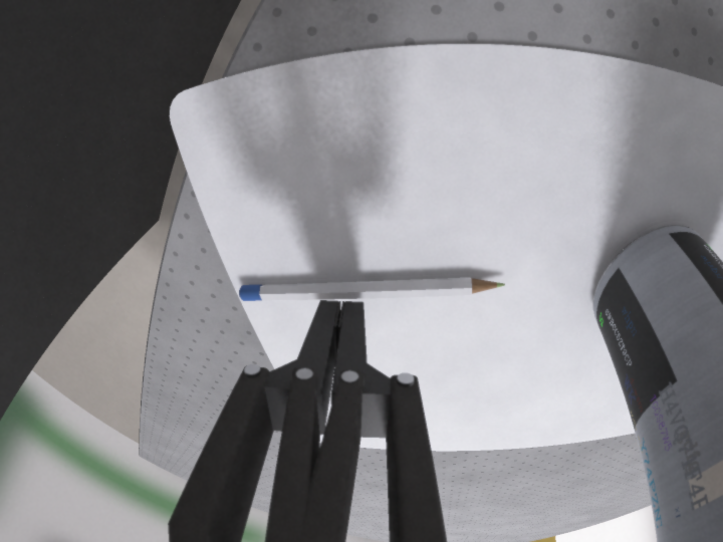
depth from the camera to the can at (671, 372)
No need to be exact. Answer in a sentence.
The distance between the lens and the can at (671, 372) is 0.07 m.
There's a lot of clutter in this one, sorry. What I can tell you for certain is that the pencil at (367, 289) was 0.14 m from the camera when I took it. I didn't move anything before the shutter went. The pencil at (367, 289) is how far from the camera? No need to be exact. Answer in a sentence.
The pencil at (367, 289) has a depth from the camera of 0.14 m.
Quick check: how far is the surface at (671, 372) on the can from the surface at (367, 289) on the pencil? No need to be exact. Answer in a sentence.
The segment joining the surface at (671, 372) on the can and the surface at (367, 289) on the pencil has a length of 0.12 m.
